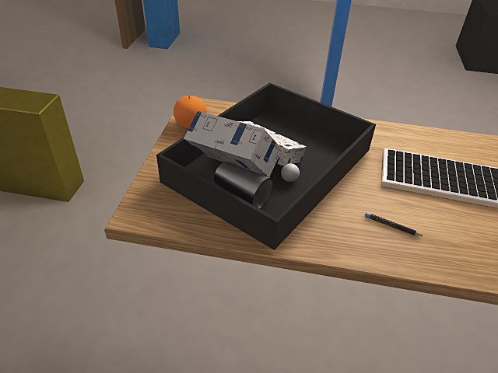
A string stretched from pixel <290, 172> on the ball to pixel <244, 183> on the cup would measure 12.5cm.
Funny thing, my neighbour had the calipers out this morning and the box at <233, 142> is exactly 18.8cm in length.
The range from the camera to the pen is 85.3cm.
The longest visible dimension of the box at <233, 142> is 18.8cm.
